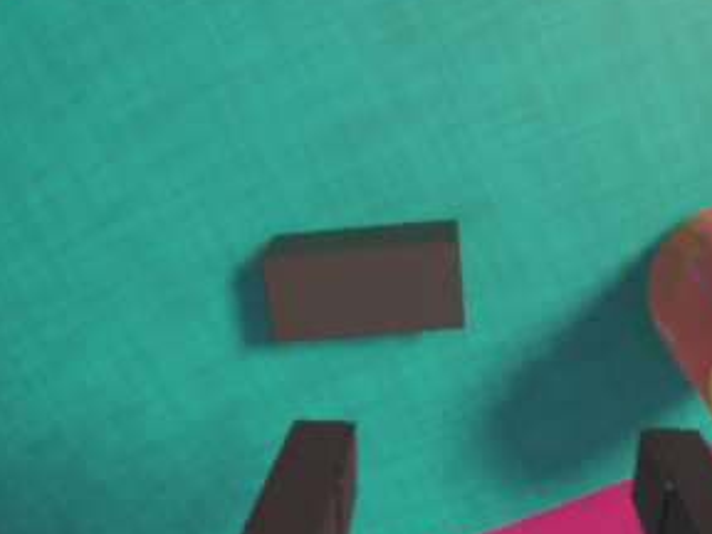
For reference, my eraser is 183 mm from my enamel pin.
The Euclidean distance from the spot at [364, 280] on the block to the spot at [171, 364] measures 102 mm.
